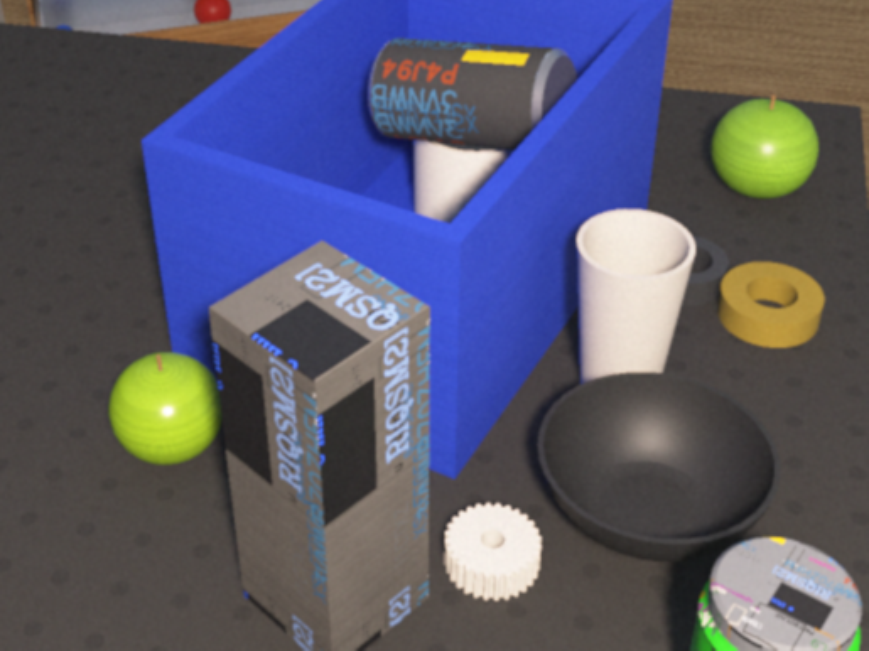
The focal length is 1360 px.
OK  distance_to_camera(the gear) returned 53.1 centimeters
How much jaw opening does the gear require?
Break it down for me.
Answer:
Distance ≈ 53.1 cm (as stated)
Endpoints: (446, 551), (539, 551)
Apparent size = 539 − 446 = 93 px
True size = distance × apparent size ÷ focal length = 53.1 × 93 ÷ 1360 = 3.6 cm
